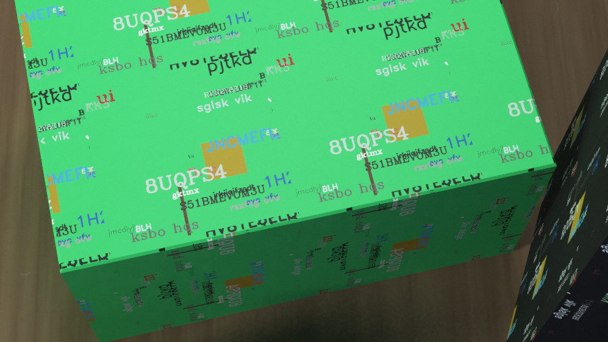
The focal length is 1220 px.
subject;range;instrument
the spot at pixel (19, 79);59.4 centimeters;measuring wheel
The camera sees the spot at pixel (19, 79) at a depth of 59.4 centimeters.
